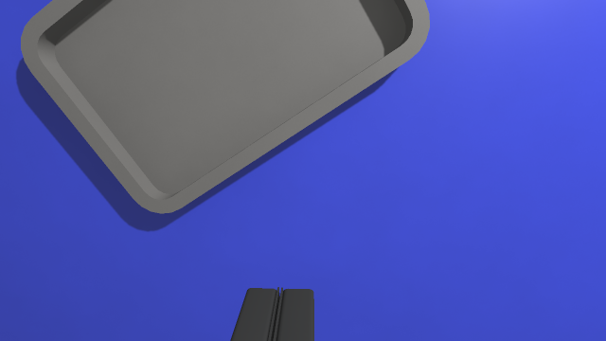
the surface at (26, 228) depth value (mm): 186
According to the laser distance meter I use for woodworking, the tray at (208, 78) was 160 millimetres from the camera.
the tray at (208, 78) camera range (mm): 160
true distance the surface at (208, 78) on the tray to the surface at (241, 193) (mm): 67
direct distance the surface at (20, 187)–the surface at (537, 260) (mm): 318
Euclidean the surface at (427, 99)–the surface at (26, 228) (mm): 251
